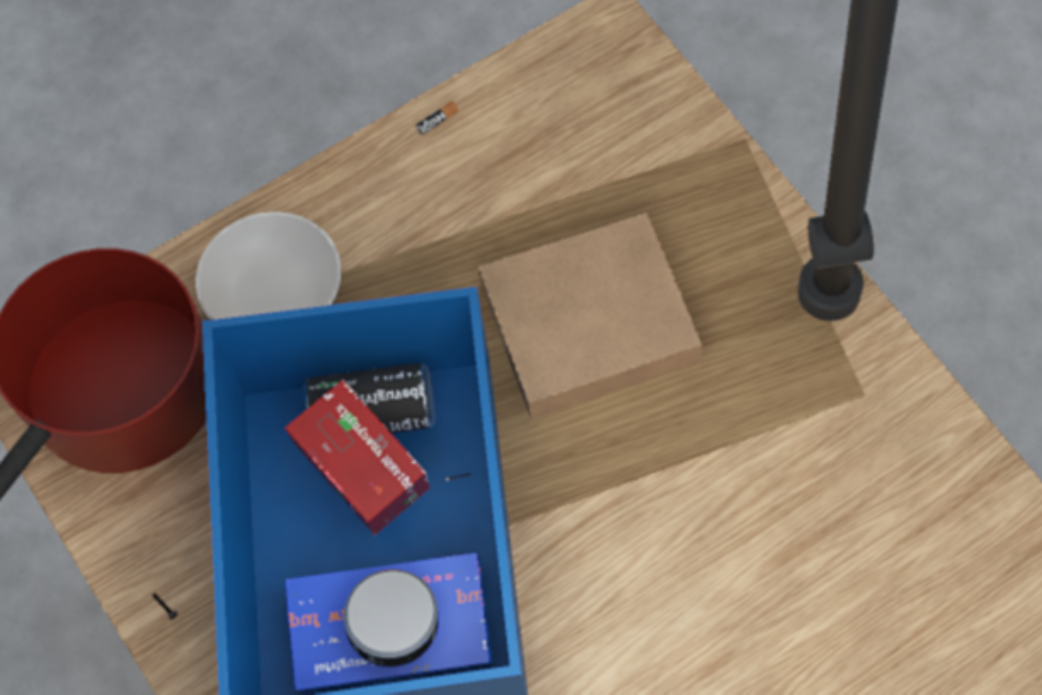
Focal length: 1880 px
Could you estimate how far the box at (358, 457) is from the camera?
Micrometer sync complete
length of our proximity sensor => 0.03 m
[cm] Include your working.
Real size ≈ 12.9 cm
Edges: (313, 405), (404, 509)
Size in the image = √((404 - 313)² + (509 - 405)²) = 138 px
Distance from the camera = focal length × real size / size in the image = 1880 × 12.9 / 138 = 175.7 cm
